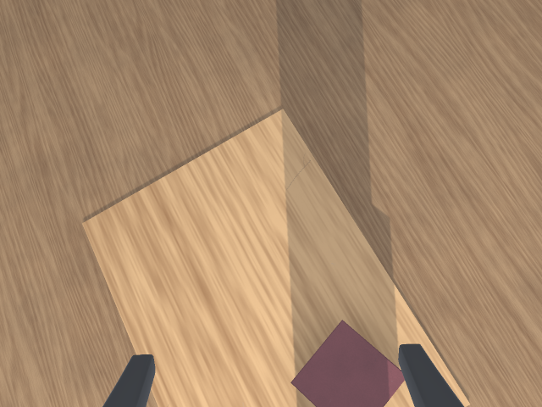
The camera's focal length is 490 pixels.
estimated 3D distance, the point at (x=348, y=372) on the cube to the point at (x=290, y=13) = 34.8 cm.
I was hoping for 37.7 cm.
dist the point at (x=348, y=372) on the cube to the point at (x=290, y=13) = 34.8 cm.
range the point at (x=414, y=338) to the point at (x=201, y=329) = 17.5 cm.
